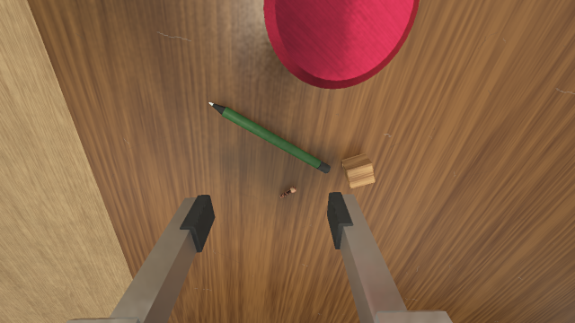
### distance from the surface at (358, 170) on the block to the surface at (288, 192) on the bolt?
About 88mm

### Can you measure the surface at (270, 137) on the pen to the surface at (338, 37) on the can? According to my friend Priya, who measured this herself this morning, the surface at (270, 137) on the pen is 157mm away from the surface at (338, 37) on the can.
157mm

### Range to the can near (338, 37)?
About 75mm

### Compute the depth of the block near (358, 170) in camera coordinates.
About 233mm

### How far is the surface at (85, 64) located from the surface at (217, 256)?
About 283mm

